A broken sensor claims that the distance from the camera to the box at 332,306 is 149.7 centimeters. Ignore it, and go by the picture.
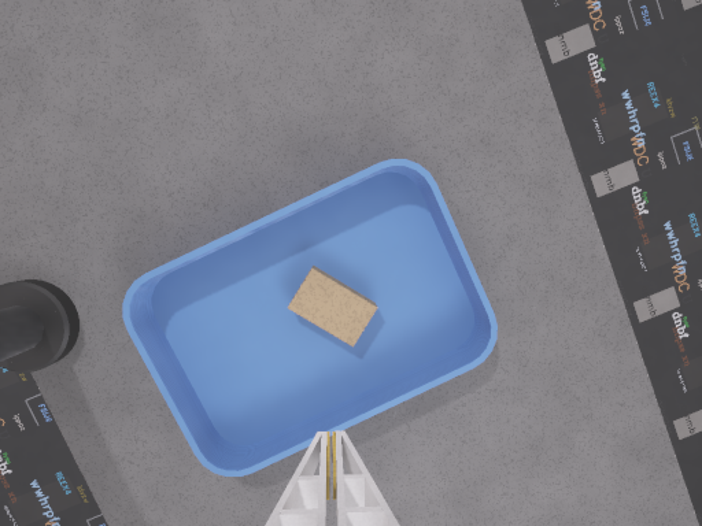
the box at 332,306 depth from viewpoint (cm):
40.3
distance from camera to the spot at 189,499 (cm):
44.7
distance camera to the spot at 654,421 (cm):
46.2
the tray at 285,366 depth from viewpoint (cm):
43.6
